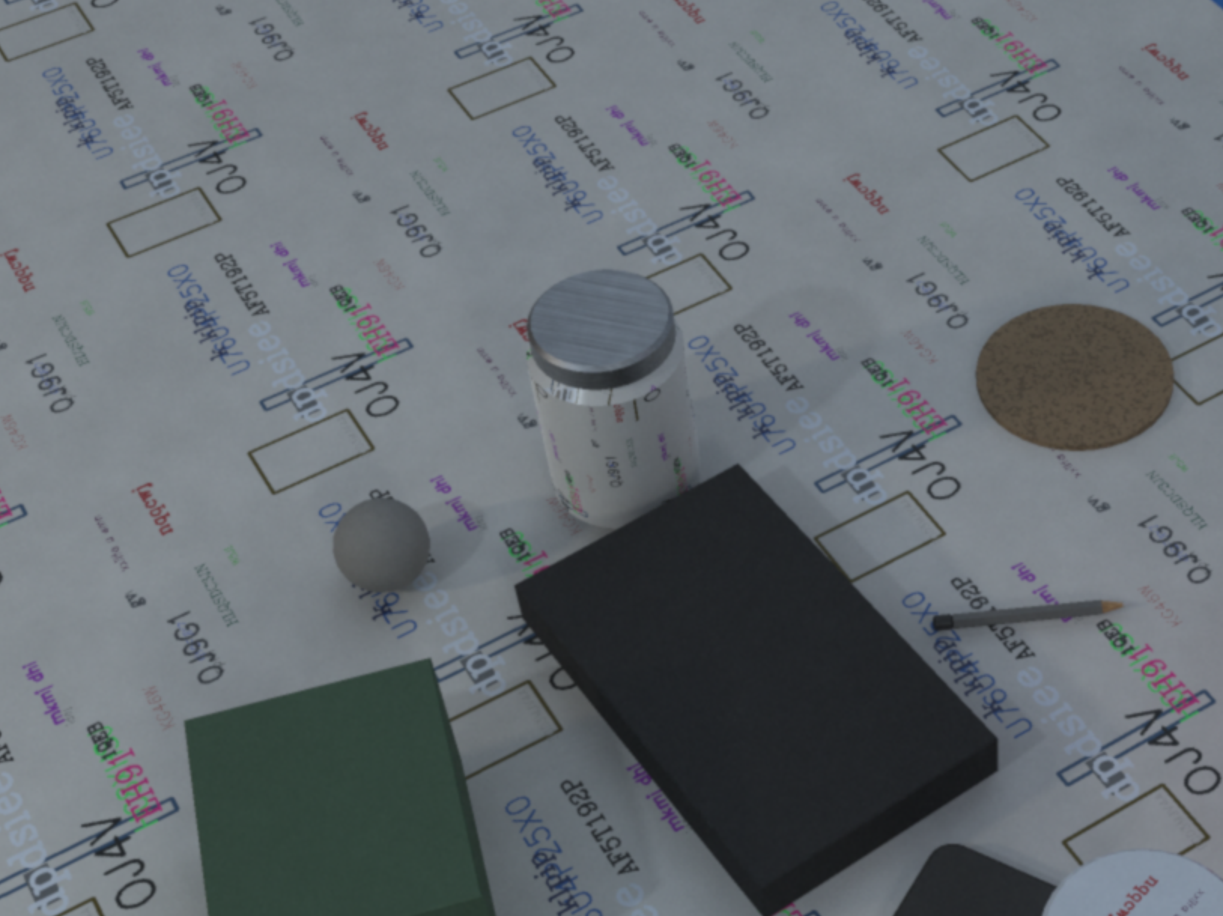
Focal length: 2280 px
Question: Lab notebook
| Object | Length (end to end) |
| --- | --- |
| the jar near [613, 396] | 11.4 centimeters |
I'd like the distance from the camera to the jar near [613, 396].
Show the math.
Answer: Real size ≈ 11.4 cm (given)
Endpoints: (588, 271), (640, 515)
Size in pixels = sqrt((640 - 588)^2 + (515 - 271)^2) = 249 px
Depth = focal length * real size / size in pixels = 2280 * 11.4 / 249 = 104.4 cm
